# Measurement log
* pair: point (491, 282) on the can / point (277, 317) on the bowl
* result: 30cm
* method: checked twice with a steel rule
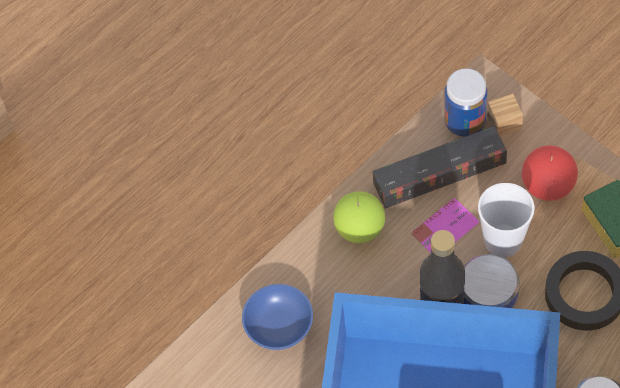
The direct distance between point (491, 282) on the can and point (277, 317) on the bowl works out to 30cm.
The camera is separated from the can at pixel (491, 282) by 226cm.
